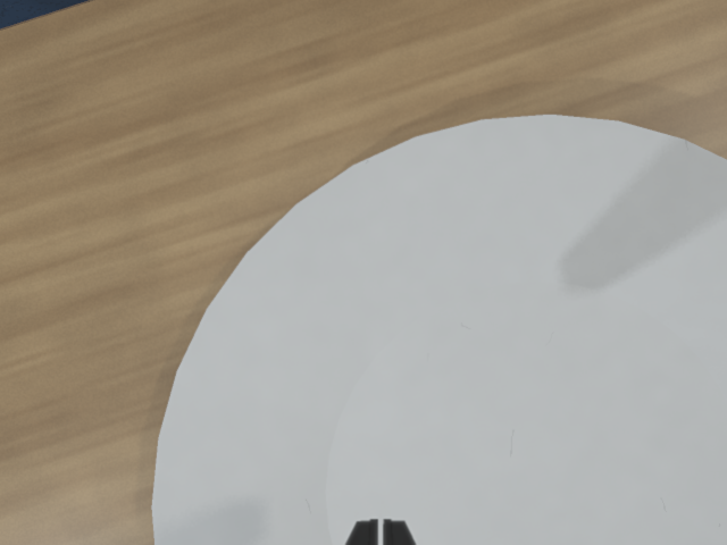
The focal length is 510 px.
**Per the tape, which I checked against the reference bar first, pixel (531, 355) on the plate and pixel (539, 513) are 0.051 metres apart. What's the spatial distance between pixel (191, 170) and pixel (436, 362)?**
about 0.102 metres

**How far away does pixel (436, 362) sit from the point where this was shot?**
about 0.164 metres

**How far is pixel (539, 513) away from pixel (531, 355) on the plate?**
0.051 metres

